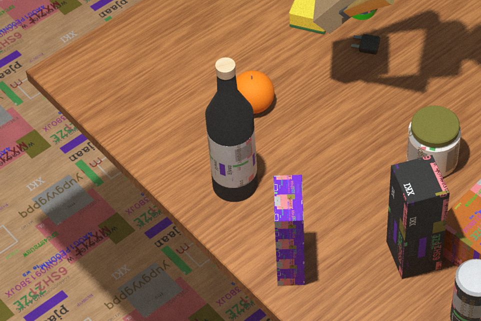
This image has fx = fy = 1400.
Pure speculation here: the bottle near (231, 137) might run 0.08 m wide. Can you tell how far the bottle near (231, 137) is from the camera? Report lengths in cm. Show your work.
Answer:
Actual span ≈ 7.4 cm
Endpoints: (207, 131), (254, 127)
Span in the image = sqrt((254 - 207)^2 + (131 - 127)^2) = 47 px
Distance = focal length * actual span / span in the image = 1400 * 7.4 / 47 = 220.4 cm
